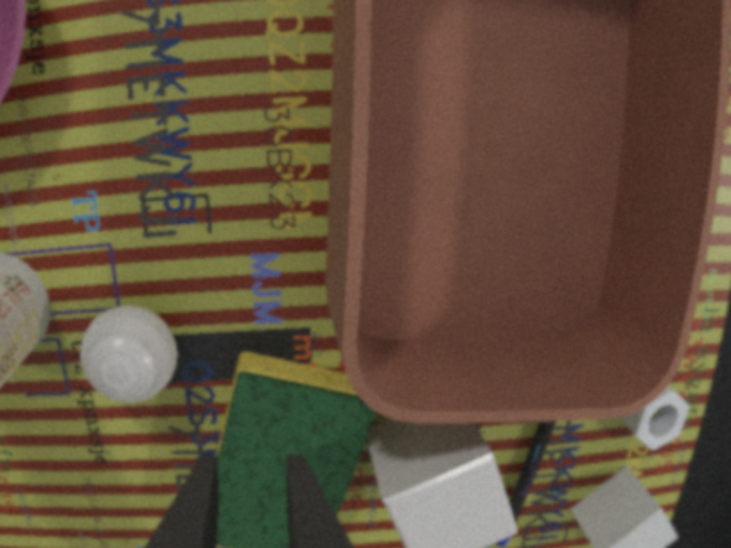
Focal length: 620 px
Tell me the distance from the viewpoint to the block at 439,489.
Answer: 24.6cm
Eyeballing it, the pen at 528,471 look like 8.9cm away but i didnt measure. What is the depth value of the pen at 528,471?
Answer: 31.7cm
